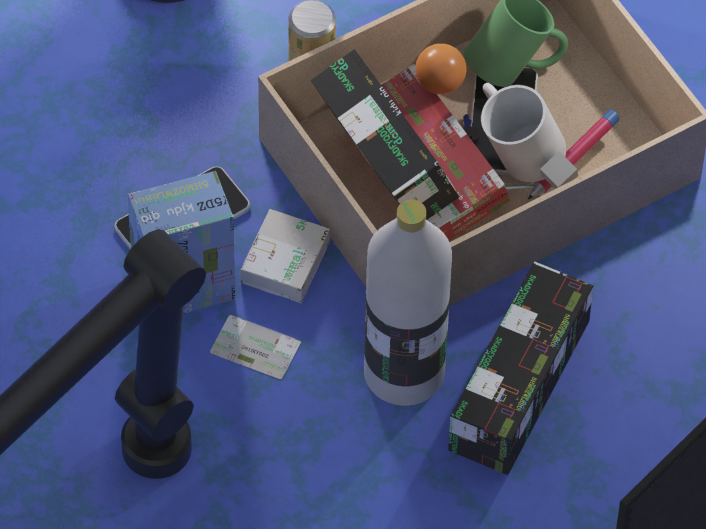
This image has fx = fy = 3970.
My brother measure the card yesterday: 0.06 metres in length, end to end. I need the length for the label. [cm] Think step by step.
Actual size ≈ 6.0 cm (given)
Answer: 6.0 cm
